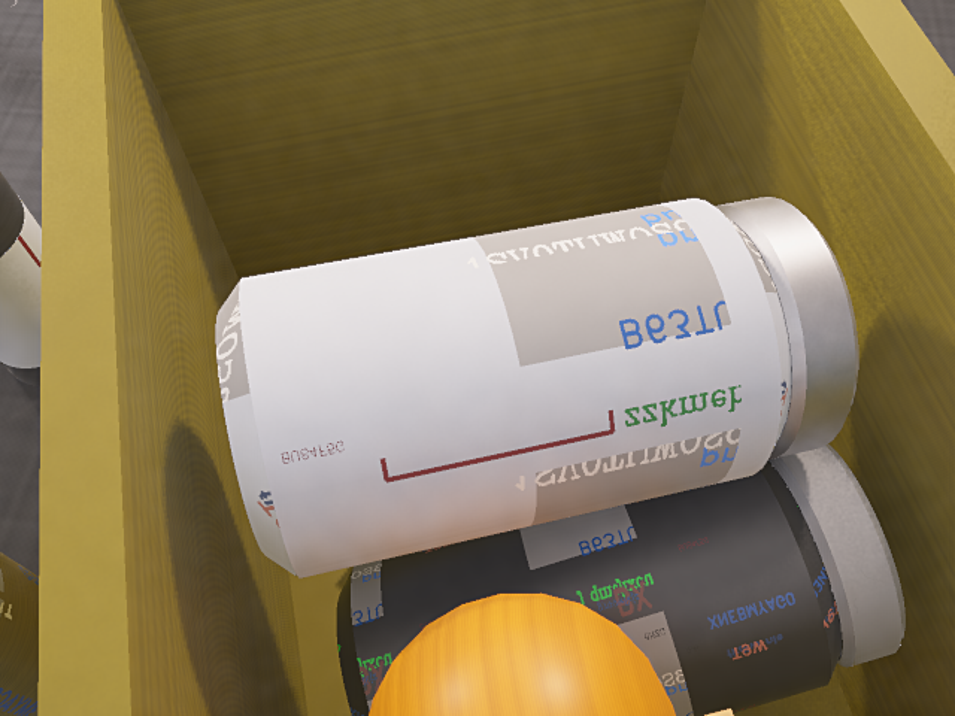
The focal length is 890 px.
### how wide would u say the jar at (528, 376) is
6.2 centimetres.

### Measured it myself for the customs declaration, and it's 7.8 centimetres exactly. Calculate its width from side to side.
7.8 centimetres.

